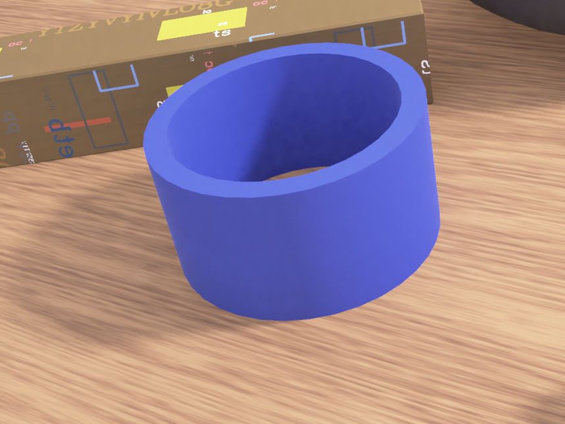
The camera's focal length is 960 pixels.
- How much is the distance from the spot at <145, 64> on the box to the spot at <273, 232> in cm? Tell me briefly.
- Estimated: 12.8 cm.
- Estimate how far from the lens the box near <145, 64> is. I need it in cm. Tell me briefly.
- Estimated at 37.5 cm.
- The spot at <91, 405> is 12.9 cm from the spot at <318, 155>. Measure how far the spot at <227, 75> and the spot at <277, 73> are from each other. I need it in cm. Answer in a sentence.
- I get 1.8 cm.
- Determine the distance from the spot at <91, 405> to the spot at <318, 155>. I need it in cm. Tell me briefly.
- From what you told me, 12.9 cm.
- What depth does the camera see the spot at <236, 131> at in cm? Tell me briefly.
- 34.5 cm from the camera.
